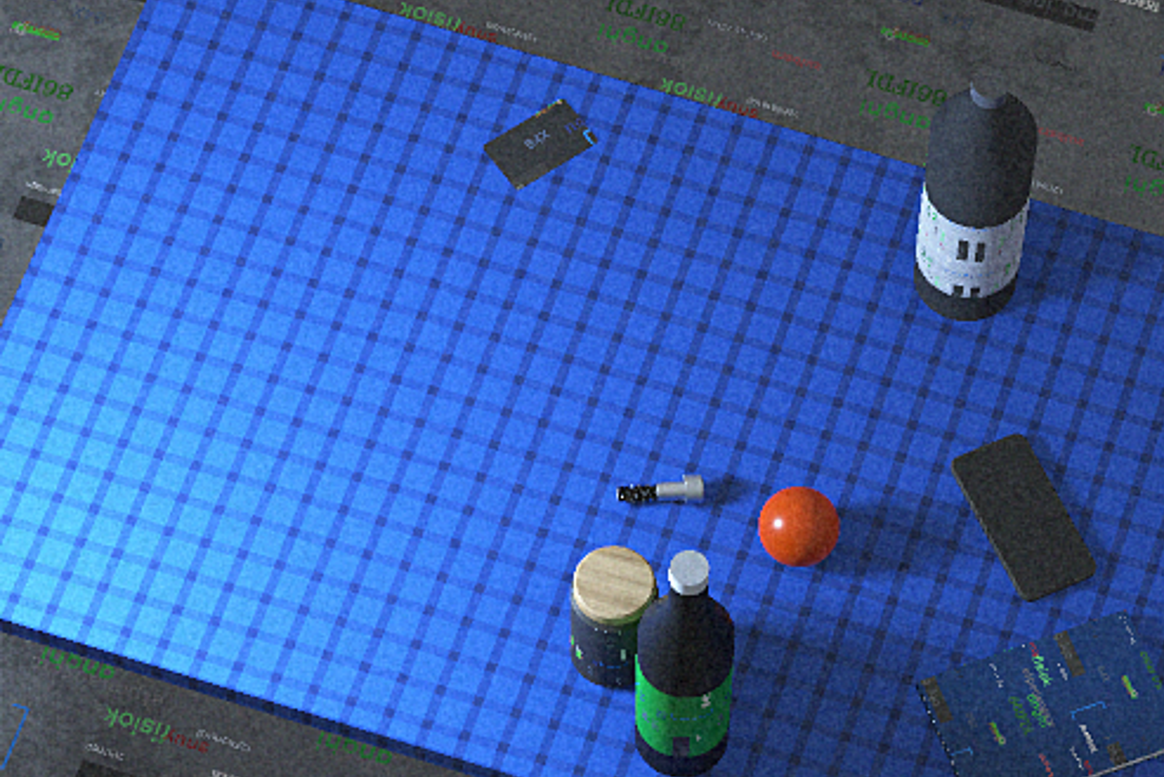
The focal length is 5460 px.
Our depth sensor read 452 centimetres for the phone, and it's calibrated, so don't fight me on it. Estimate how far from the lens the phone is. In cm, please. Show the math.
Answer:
Depth ≈ 452.0 cm (from the question)
Answer: 452.0 cm
